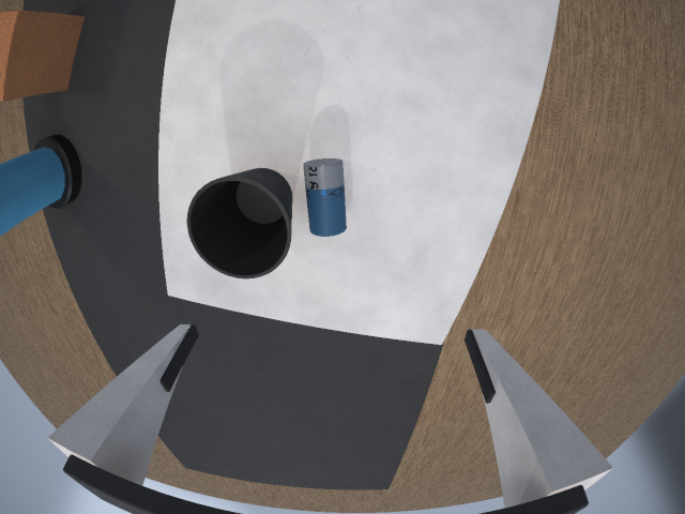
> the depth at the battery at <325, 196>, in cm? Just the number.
24.8
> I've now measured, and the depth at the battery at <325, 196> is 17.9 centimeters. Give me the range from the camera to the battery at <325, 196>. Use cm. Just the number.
17.9
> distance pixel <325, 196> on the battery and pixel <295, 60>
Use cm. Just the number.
8.7
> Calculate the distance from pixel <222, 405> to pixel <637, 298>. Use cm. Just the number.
174.3
